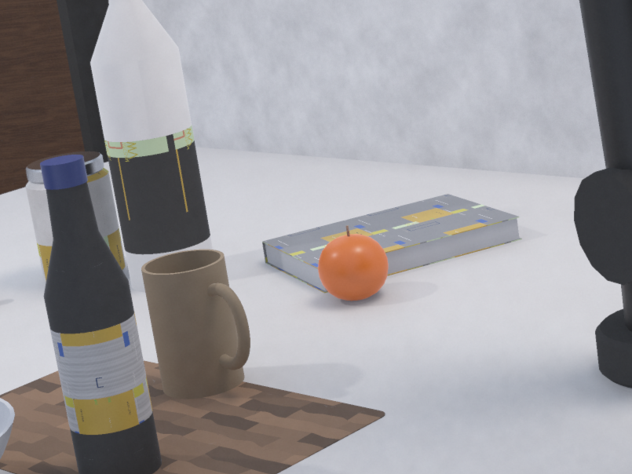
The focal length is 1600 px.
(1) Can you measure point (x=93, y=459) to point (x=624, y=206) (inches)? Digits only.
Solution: 16.3
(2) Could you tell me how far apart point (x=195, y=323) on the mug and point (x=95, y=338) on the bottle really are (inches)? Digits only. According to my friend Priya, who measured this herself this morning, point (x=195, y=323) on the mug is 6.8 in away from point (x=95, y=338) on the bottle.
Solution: 6.8
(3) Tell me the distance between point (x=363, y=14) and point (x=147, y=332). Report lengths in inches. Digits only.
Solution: 25.9
